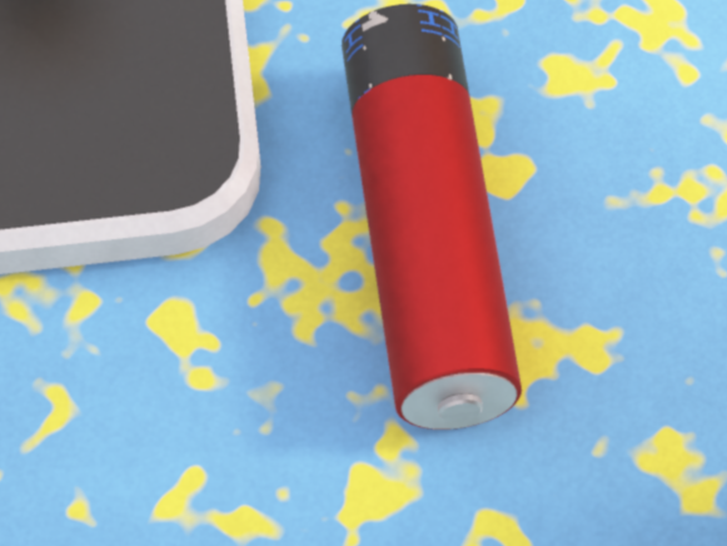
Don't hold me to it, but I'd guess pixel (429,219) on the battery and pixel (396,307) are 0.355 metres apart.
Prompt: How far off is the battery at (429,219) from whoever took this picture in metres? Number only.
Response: 0.291

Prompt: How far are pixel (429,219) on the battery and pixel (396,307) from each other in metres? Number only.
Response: 0.011

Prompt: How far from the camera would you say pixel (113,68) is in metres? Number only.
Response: 0.31

